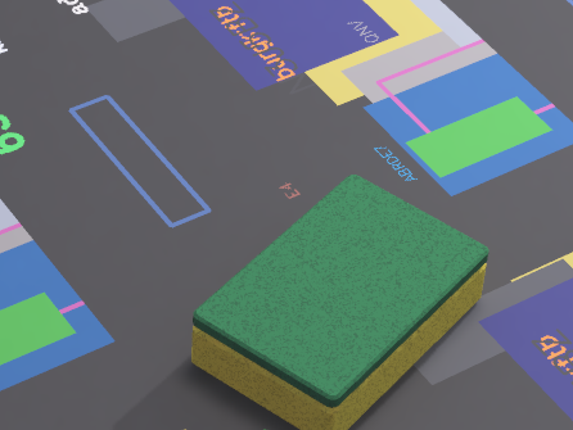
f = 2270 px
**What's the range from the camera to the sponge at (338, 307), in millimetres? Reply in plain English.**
In camera coordinates, the sponge at (338, 307) has a depth of 770 mm.

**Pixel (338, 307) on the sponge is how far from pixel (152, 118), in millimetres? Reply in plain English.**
Straight-line distance, pixel (338, 307) on the sponge to pixel (152, 118): 141 mm.

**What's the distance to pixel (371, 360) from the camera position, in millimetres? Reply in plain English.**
The distance between the lens and pixel (371, 360) is 754 mm.

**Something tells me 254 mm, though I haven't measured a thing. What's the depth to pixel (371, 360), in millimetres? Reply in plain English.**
Relative to the camera, pixel (371, 360) sits at a depth of 754 mm.

